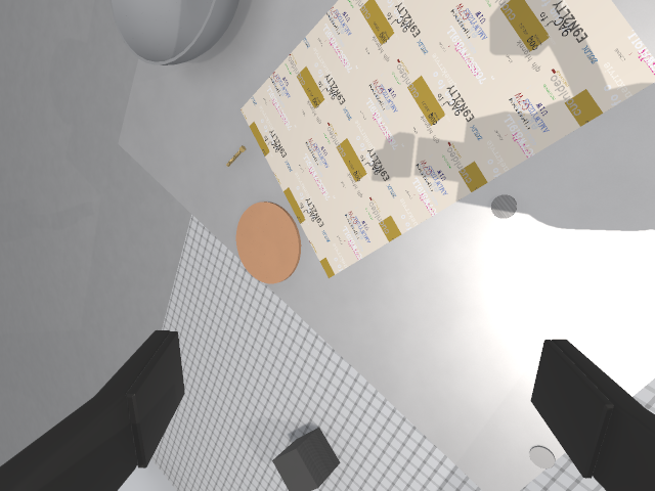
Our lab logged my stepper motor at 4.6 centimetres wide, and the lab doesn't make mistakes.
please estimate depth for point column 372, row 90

About 35.3 centimetres.

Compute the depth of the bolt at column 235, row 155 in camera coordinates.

About 44.6 centimetres.

